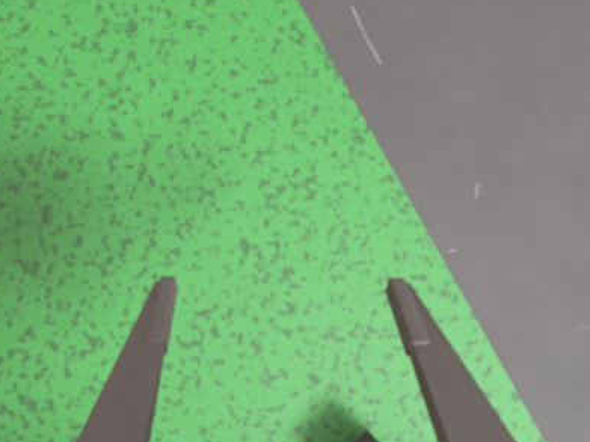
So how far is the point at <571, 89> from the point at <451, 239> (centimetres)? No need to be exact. About 12 centimeters
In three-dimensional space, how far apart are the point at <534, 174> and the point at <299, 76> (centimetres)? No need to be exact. About 15 centimeters
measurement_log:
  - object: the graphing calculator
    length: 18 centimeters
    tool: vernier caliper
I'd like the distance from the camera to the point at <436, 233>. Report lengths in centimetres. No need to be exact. About 25 centimeters
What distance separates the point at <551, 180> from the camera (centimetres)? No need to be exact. About 26 centimeters
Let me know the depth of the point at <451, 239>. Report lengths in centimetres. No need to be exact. About 25 centimeters
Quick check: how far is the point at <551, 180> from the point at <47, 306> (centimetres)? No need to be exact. About 29 centimeters
